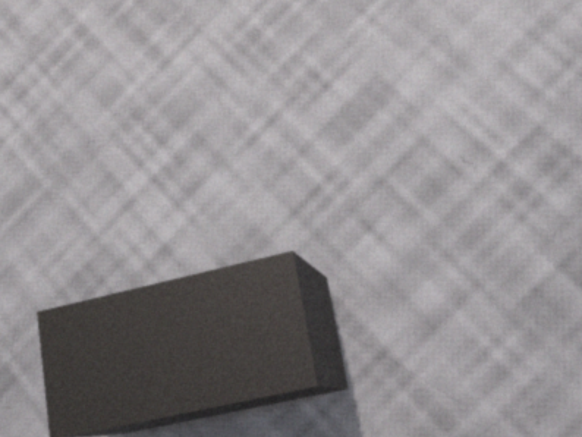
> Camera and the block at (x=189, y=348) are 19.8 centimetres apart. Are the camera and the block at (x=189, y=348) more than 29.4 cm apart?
No.
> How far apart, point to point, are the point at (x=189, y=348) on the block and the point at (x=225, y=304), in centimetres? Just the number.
1.5
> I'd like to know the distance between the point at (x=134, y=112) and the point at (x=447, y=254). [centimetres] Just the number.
12.5
